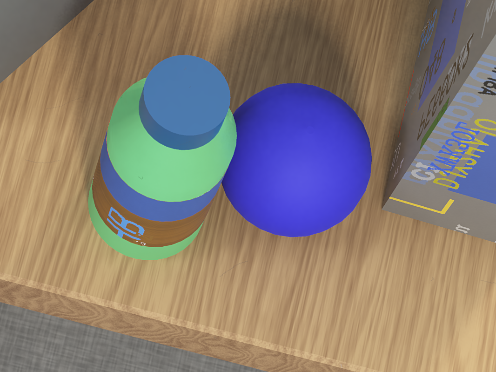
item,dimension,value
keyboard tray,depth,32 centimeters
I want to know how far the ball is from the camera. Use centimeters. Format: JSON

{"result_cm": 78.7}

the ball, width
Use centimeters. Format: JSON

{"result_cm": 5.2}

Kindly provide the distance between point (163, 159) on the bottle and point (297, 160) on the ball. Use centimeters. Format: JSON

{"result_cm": 6.3}

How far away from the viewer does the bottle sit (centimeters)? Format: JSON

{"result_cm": 74.6}

